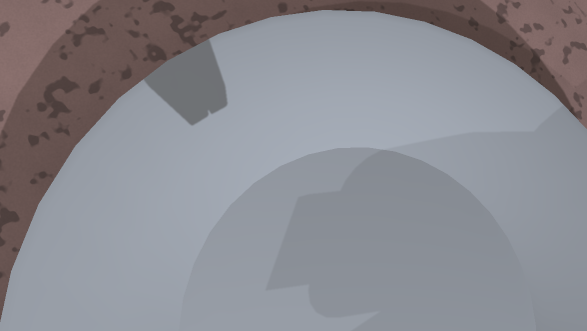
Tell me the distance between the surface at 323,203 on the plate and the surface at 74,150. 8.6 centimetres
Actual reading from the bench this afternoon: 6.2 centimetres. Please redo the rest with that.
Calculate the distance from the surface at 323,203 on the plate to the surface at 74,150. 6.2 centimetres
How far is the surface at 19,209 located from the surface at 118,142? 3 centimetres
